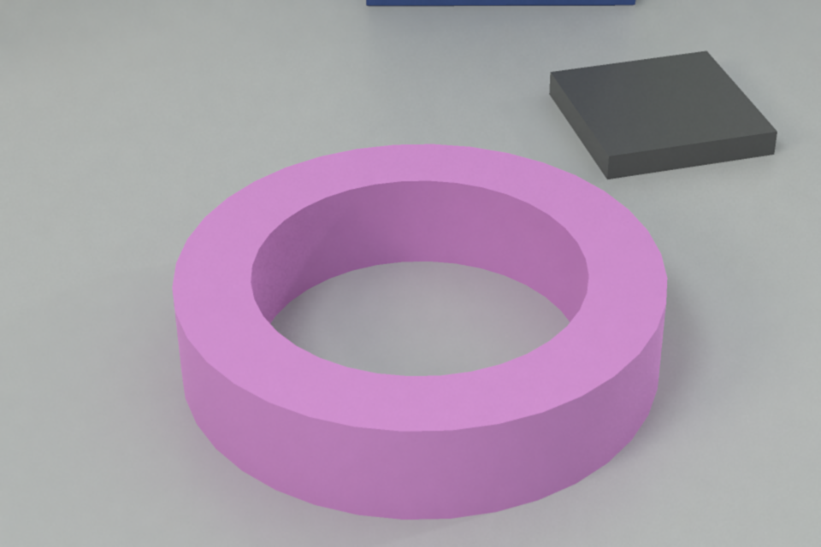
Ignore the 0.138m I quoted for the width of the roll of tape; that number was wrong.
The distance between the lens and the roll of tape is 0.333m.
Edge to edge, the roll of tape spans 0.105m.
